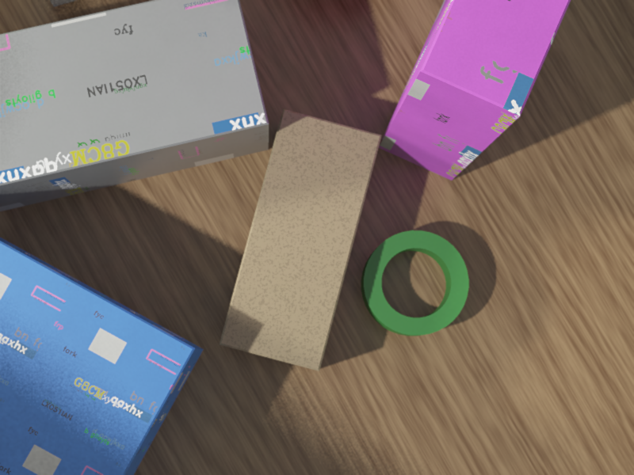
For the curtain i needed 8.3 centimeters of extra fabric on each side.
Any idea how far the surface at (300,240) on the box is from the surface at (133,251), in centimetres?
8.7 centimeters
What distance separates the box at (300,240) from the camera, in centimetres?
61.7 centimeters
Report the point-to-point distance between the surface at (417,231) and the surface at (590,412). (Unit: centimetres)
11.9 centimeters
